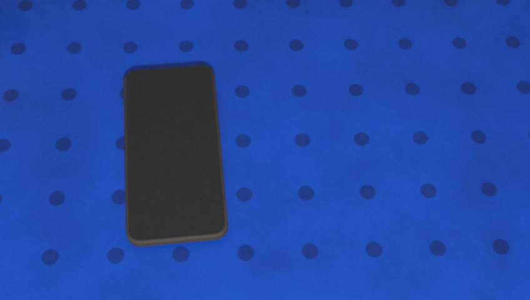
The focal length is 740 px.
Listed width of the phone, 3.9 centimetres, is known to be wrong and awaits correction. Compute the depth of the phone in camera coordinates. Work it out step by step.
Physical size ≈ 7.0 cm
Edge pixels: (125, 159), (221, 151)
Size in the image = sqrt((221 - 125)^2 + (159 - 151)^2) = 96 px
Depth = focal length * physical size / size in the image = 740 * 7.0 / 96 = 54.0 cm
